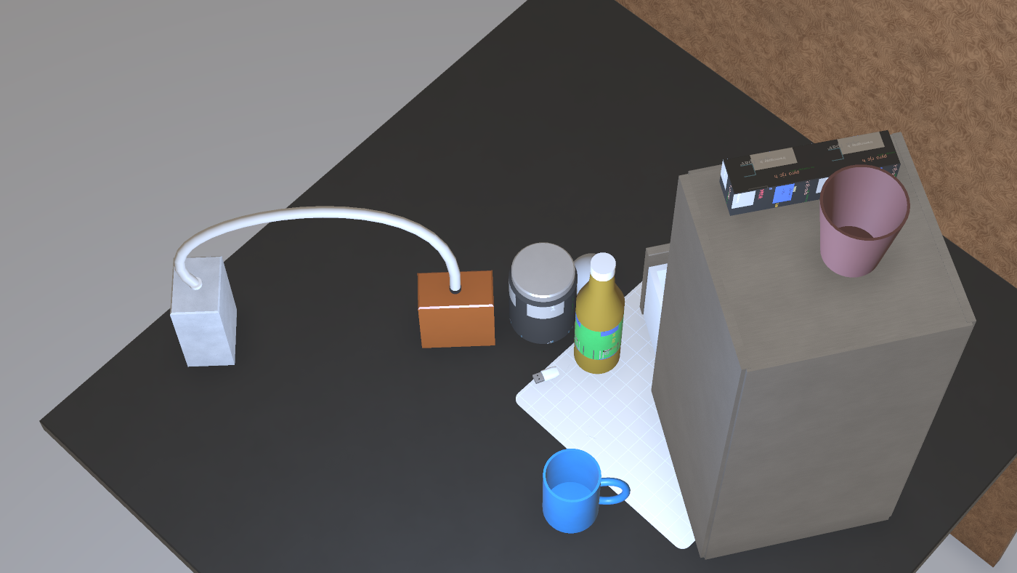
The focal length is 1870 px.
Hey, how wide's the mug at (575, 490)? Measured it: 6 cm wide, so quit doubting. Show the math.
Actual size = 6.0 cm (as stated)
So the width is 6.0 cm.
